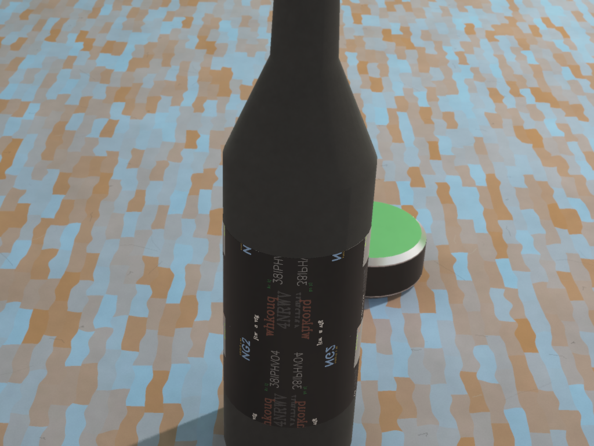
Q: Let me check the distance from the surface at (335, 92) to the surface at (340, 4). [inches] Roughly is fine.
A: Measured point to point, the surface at (335, 92) and the surface at (340, 4) are 31 inches apart.
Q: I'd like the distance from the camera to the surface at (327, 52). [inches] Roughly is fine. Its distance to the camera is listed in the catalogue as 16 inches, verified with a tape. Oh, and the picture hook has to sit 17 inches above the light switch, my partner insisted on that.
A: The camera sees the surface at (327, 52) at a depth of 16 inches.
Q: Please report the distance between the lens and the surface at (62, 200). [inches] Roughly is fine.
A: Seen from the camera, the surface at (62, 200) lies at a depth of 29 inches.
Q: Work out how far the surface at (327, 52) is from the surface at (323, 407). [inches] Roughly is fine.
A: Measured point to point, the surface at (327, 52) and the surface at (323, 407) are 7 inches apart.
